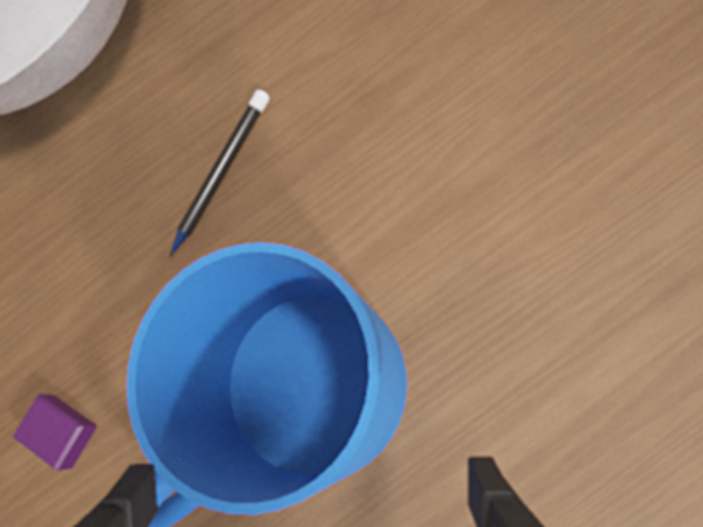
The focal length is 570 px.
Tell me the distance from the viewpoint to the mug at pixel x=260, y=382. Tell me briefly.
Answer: Looks like 0.262 m.
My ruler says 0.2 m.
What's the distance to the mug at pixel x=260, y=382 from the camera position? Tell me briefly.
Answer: The depth is 0.2 m.
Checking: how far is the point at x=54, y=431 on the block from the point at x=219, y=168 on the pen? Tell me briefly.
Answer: I get 0.113 m.
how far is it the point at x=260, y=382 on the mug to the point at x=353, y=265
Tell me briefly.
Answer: Straight line: 0.053 m.
